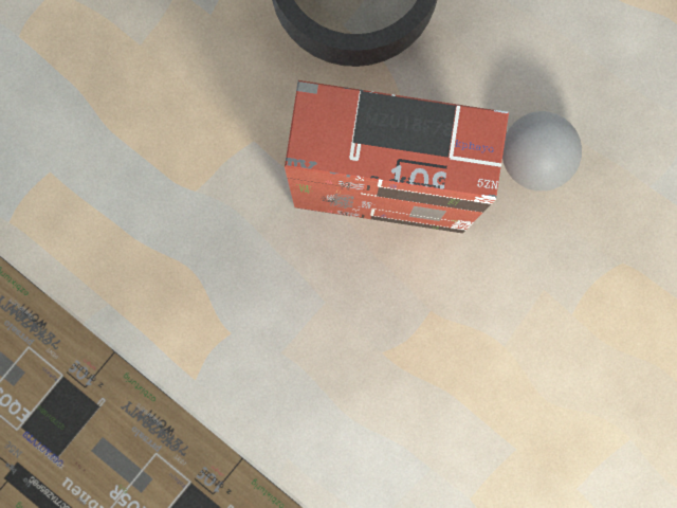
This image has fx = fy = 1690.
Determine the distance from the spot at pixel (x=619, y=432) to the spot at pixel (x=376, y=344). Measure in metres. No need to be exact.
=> The vector from the spot at pixel (x=619, y=432) to the spot at pixel (x=376, y=344) has a length of 0.14 metres.
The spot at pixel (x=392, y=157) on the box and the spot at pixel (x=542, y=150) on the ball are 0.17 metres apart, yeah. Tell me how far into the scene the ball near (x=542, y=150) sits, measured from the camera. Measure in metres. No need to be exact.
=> The z-distance from the camera to the ball near (x=542, y=150) is 0.87 metres.
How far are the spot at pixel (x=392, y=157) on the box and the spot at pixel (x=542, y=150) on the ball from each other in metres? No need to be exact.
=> The segment joining the spot at pixel (x=392, y=157) on the box and the spot at pixel (x=542, y=150) on the ball has a length of 0.17 metres.
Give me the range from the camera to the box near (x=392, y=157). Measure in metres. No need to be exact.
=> The distance from the camera to the box near (x=392, y=157) is 0.72 metres.
